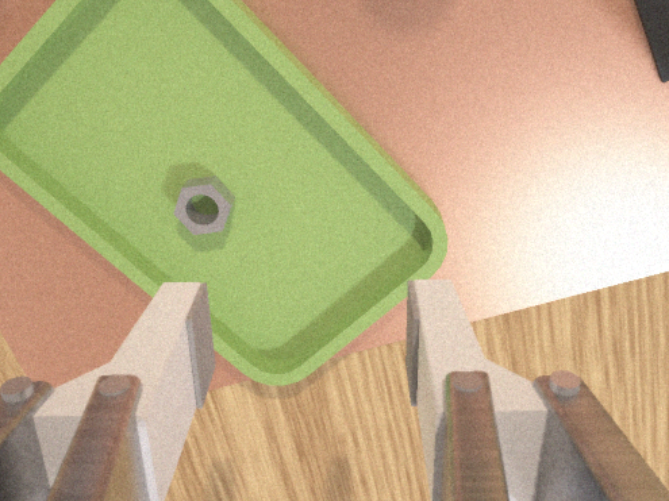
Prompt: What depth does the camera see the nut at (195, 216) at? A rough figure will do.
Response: About 26 cm.

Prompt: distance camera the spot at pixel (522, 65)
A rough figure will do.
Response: About 24 cm.

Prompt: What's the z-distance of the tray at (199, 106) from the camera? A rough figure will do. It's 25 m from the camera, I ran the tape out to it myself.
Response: That 25 m doesn't fit this picture. I'd estimate 25 cm.

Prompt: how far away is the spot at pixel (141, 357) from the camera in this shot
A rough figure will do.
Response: About 12 cm.

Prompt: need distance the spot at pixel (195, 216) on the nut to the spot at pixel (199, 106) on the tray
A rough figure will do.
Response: About 4 cm.

